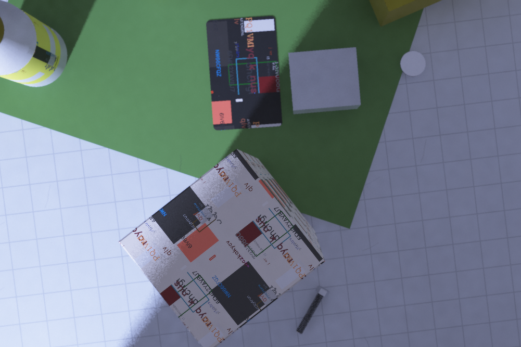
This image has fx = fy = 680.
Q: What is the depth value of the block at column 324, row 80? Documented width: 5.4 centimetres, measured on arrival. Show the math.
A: True span = 5.4 cm, as given
Edges: (291, 83), (358, 77)
Span in the image = sqrt((358 - 291)**2 + (83 - 77)**2) = 67 px
Depth = focal length * true span / span in the image = 680 * 5.4 / 67 = 54.8 cm
